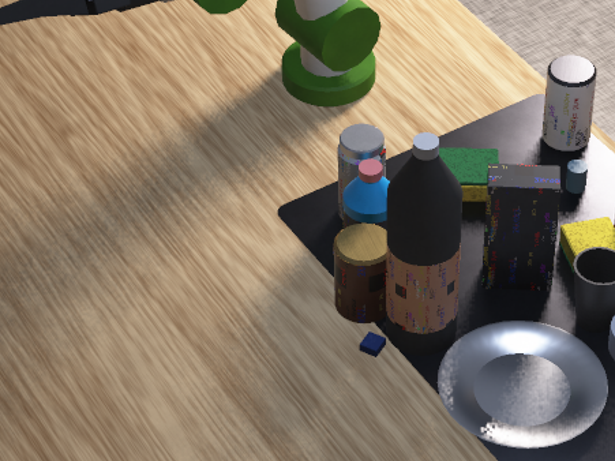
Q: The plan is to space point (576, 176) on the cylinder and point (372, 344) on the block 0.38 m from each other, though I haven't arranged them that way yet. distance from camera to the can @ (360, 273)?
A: 2.3 m
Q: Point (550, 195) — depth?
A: 2.29 m
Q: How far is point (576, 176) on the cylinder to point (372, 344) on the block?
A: 0.39 m
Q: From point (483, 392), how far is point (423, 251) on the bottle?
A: 0.2 m
